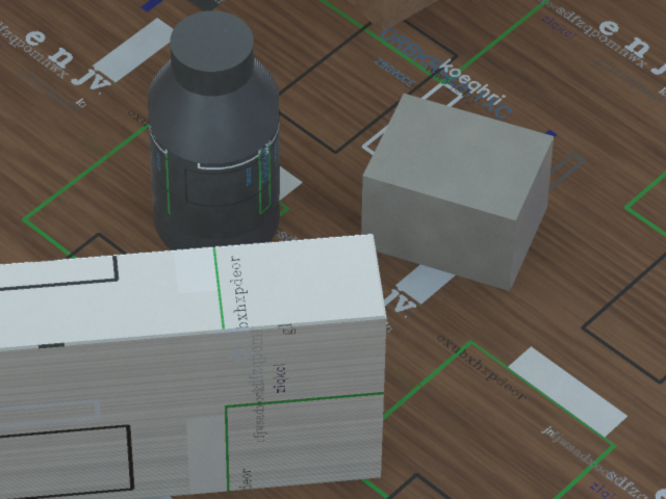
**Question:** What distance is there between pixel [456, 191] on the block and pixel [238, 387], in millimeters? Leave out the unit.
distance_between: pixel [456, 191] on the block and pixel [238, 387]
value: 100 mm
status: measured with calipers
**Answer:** 100

